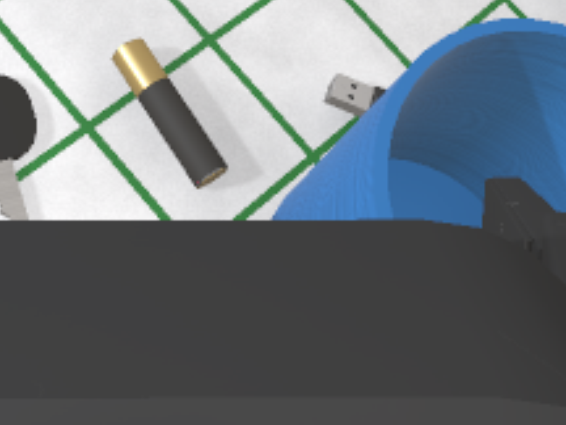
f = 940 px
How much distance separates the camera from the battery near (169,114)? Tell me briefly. 9.9 inches from the camera.
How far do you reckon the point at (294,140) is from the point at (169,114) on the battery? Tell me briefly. Approximately 1.6 inches.
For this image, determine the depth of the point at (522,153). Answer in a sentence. The depth is 9.9 inches.
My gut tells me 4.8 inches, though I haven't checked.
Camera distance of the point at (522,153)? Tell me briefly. Roughly 9.9 inches.
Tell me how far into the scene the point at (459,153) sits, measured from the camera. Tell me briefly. About 10.4 inches.
